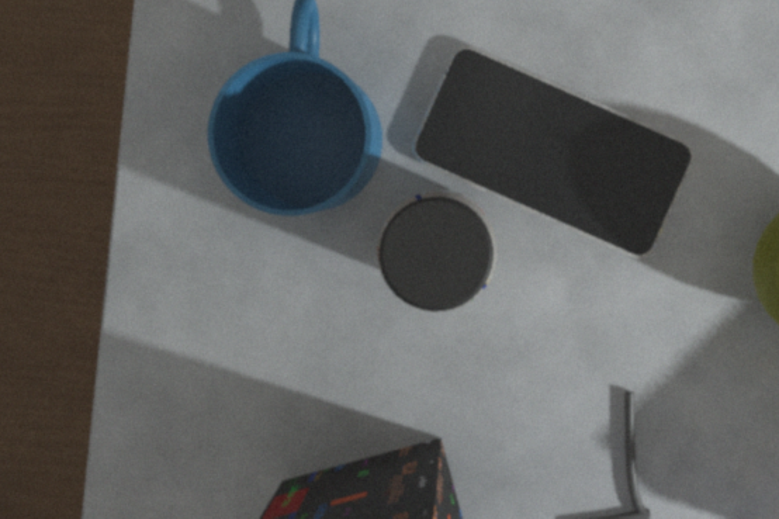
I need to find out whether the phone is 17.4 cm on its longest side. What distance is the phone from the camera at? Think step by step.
Actual size: about 15.5 cm
Endpoints: (432, 98), (672, 205)
Size in the image = sqrt((672 - 432)^2 + (205 - 98)^2) = 263 px
Focal length: about 1130 px
Depth = focal length * actual size / size in the image = 1130 * 15.5 / 263 = 66.6 cm
